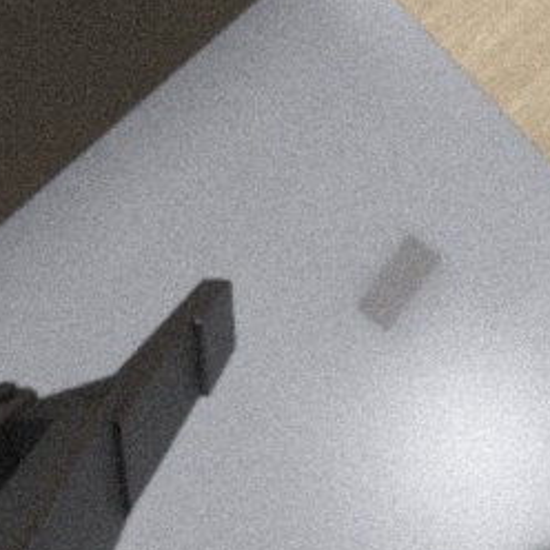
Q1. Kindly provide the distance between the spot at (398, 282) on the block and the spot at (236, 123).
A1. Roughly 5.4 inches in a straight line.

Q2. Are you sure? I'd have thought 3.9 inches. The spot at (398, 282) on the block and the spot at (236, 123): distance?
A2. About 5.4 inches, straight-line.

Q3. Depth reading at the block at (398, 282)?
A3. 14.6 inches, roughly.

